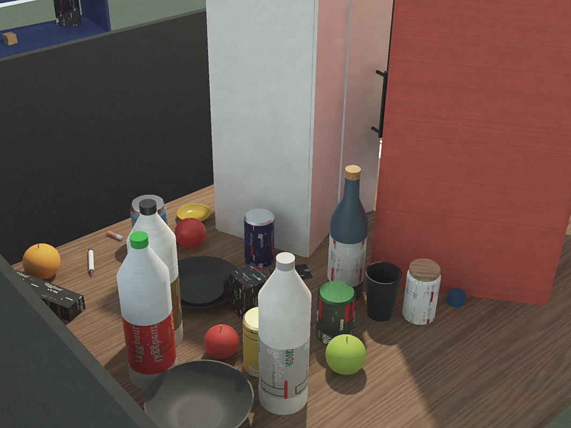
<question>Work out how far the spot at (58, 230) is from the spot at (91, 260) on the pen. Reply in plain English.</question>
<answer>The segment joining the spot at (91, 260) on the pen and the spot at (58, 230) has a length of 39 centimetres.</answer>
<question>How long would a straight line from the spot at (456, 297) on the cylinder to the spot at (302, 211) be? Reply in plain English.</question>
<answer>The segment joining the spot at (456, 297) on the cylinder and the spot at (302, 211) has a length of 38 centimetres.</answer>
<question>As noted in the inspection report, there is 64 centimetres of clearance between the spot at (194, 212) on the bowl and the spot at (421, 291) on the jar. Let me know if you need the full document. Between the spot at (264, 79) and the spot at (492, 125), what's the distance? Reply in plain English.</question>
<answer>Measured point to point, the spot at (264, 79) and the spot at (492, 125) are 46 centimetres apart.</answer>
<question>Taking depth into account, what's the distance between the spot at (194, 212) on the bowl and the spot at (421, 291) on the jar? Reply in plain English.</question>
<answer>Measured in 3D, the distance from the spot at (194, 212) on the bowl to the spot at (421, 291) on the jar is 64 centimetres.</answer>
